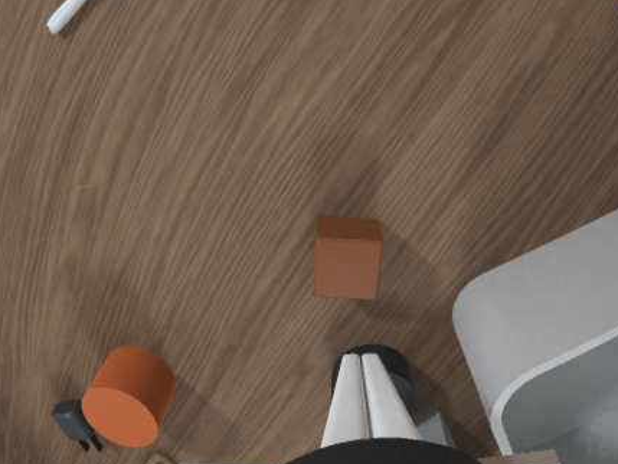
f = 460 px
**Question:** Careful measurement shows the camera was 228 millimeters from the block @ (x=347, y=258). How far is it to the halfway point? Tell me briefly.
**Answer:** Going by the figure you gave, it's 114 millimeters.

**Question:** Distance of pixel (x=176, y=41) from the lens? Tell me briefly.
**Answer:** It's 223 millimeters away.

